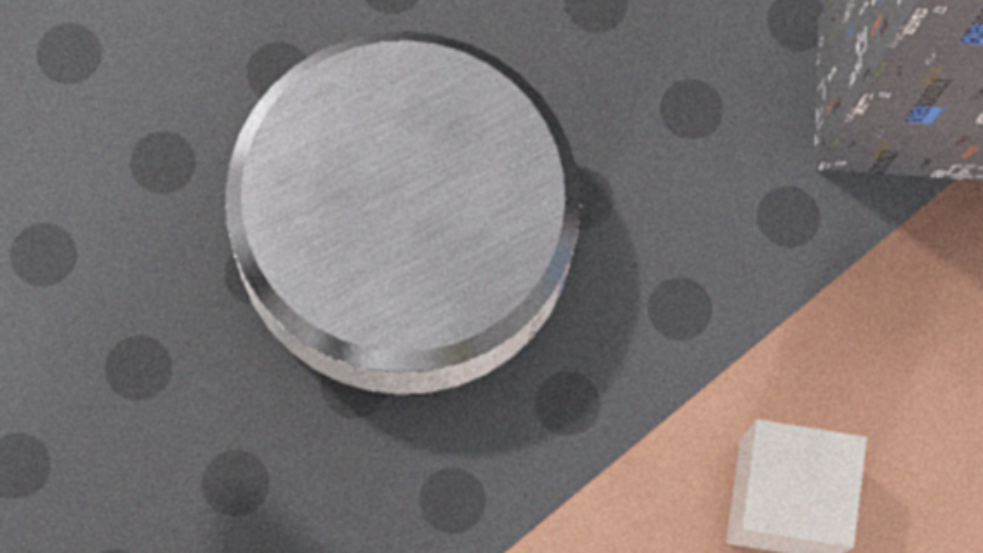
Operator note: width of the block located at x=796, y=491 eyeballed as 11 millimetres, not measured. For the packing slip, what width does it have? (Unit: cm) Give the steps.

Depth ≈ 48.8 cm
Opposite edges: (735, 480), (859, 500)
Size in pixels = √((859 − 735)² + (500 − 480)²) = 126 px
Focal length ≈ 2030 px
True size = depth × size in pixels / focal length = 48.8 × 126 / 2030 = 3.0 cm
